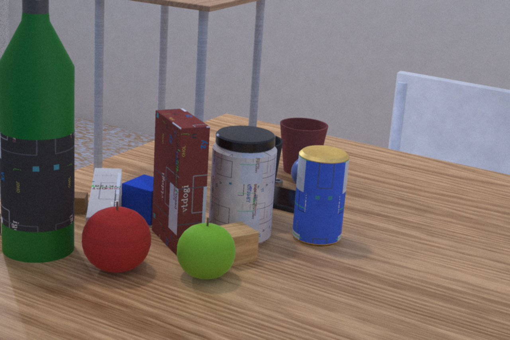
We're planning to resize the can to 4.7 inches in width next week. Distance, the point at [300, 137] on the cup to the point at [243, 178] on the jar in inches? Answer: Around 12.2 inches, point to point.
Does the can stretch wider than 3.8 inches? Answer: no
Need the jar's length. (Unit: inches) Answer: It's 5 inches long.
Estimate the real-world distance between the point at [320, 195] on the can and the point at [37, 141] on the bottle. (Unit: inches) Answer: It's about 14.3 inches.
